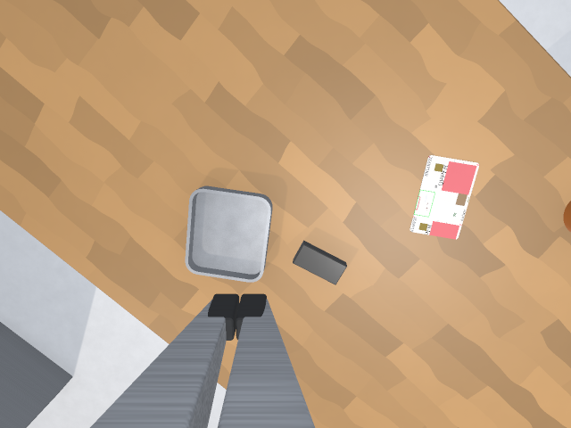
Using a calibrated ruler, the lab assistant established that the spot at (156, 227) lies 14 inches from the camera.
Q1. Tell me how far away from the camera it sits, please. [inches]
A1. 14

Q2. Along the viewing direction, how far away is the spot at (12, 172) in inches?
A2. 13.9

